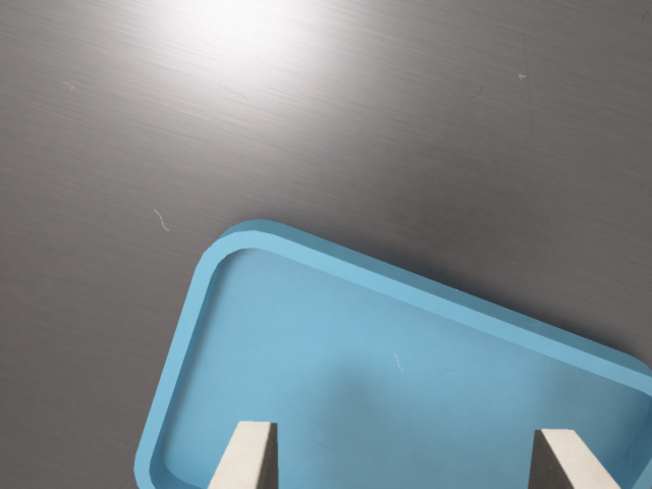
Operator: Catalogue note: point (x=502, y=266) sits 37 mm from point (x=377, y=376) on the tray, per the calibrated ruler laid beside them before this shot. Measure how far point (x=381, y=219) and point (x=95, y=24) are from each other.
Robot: about 70 mm
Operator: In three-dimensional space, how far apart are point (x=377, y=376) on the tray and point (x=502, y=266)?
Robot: 37 mm
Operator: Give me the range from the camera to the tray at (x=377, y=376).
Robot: about 126 mm
